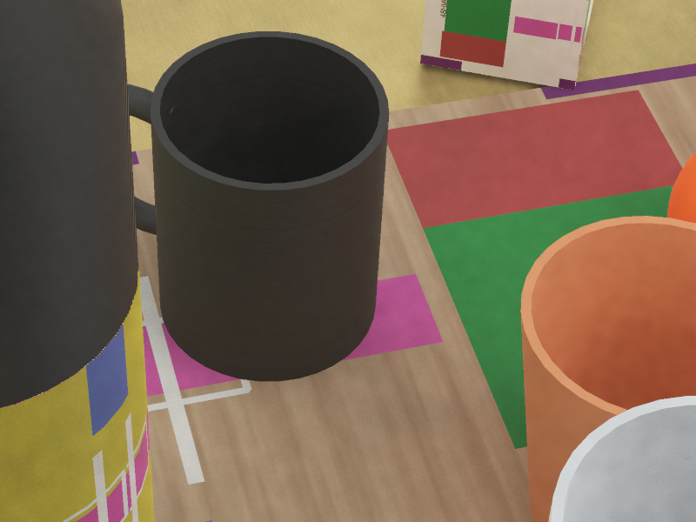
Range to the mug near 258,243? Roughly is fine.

23 inches

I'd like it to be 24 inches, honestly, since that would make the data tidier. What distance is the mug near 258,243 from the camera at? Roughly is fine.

23 inches

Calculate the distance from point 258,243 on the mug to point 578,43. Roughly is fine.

8 inches

